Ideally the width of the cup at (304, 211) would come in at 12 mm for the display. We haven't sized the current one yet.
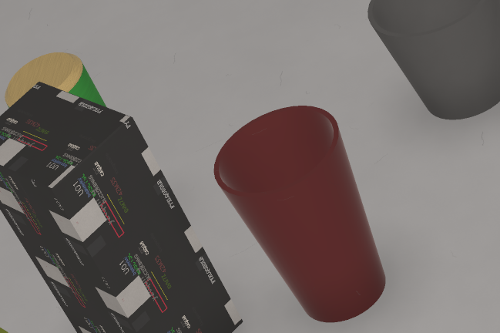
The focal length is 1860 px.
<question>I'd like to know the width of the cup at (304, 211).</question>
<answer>63 mm</answer>
